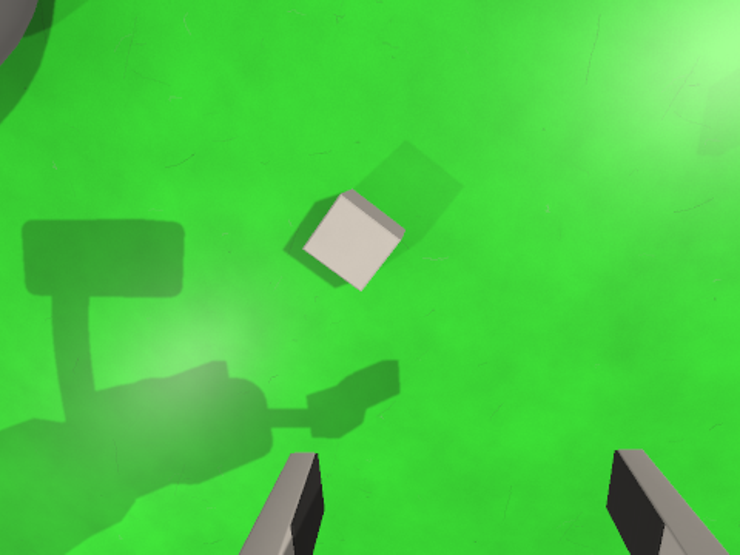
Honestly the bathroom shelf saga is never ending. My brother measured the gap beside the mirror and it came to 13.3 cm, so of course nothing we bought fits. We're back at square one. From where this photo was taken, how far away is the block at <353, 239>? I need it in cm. Roughly 18 cm.
